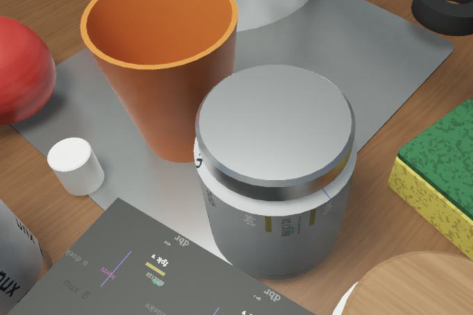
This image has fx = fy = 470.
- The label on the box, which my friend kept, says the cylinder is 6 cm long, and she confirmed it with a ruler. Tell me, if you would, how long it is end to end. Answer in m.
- 0.06 m
